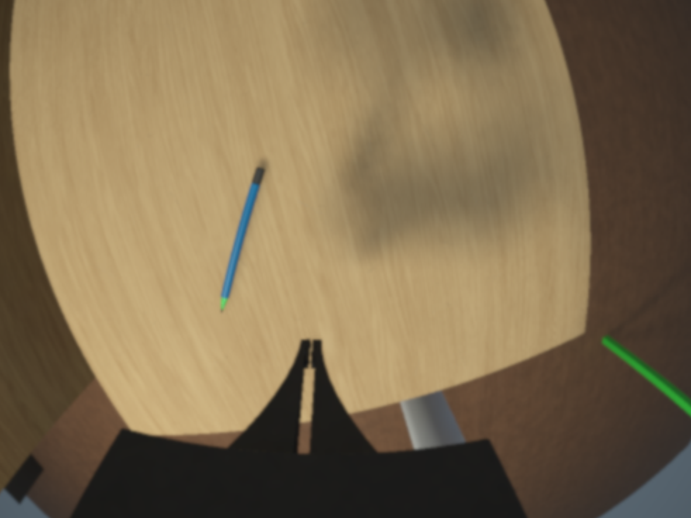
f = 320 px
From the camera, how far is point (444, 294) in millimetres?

274 millimeters.

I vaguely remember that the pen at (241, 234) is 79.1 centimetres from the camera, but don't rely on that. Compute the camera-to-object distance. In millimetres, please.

242 millimeters.

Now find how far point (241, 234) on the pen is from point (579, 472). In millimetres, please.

2841 millimeters.

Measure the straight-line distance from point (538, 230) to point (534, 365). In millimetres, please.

1229 millimeters.

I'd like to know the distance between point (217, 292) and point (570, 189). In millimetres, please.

349 millimeters.

